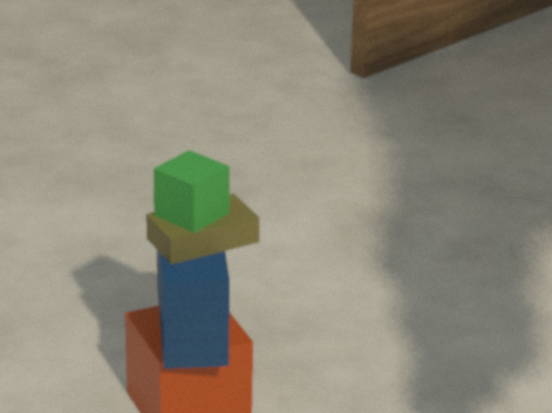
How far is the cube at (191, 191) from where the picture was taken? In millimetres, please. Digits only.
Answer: 836
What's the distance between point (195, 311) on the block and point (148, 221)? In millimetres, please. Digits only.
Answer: 52
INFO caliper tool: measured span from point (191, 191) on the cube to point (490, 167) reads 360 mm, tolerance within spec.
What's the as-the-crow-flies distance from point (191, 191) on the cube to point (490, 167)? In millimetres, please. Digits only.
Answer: 360
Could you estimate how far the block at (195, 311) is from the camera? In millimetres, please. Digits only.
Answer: 833
